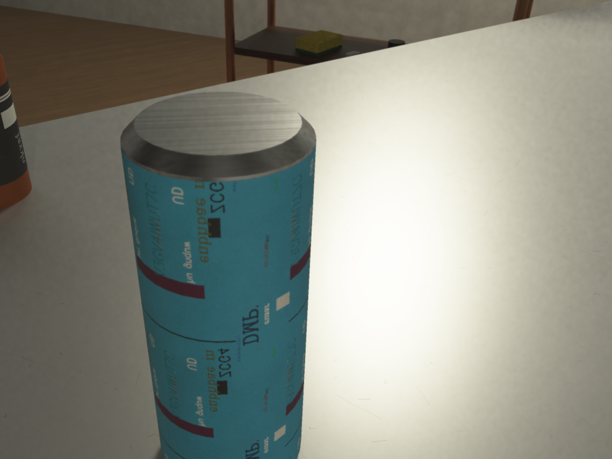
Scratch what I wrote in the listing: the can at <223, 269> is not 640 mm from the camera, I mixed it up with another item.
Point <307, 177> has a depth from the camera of 162 mm.
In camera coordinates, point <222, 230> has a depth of 152 mm.
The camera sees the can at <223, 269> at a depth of 158 mm.
